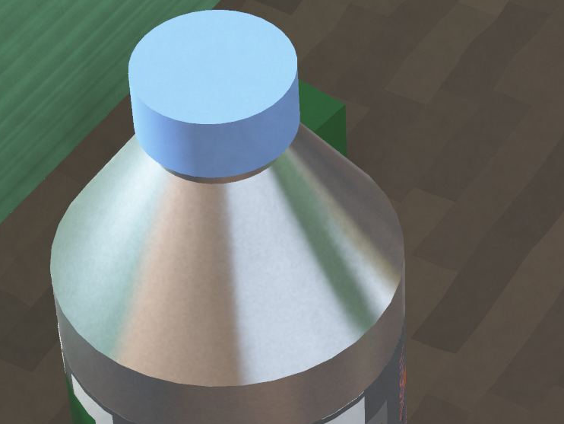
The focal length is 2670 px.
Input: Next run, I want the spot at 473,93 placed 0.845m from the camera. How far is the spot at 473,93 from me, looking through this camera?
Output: 0.694m.
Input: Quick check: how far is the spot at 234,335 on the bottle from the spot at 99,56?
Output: 0.211m.
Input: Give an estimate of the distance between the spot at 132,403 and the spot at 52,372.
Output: 0.141m.
